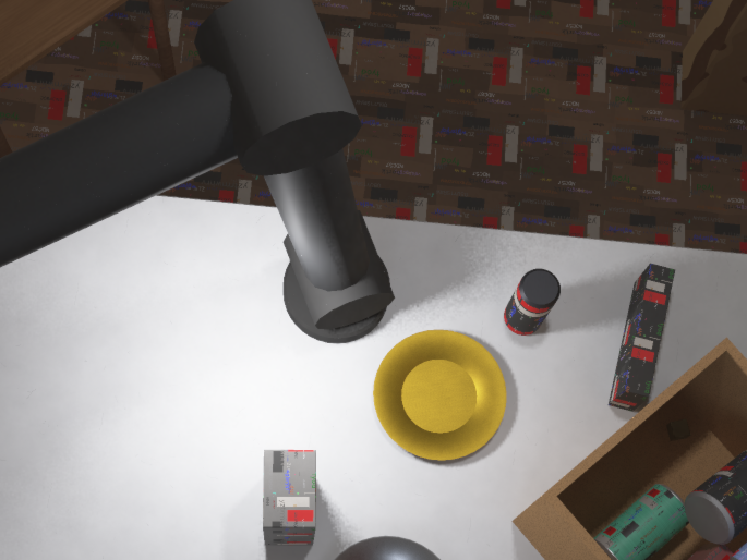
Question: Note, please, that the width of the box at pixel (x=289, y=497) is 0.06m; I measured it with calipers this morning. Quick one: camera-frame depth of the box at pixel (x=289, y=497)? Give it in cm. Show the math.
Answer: Real span = 6.0 cm (from the question)
Edge pixels: (263, 497), (315, 497)
Span in the image = 315 − 263 = 52 px
Focal length ≈ 1370 px
Distance = focal length × real span ÷ span in the image = 1370 × 6.0 ÷ 52 = 158.1 cm
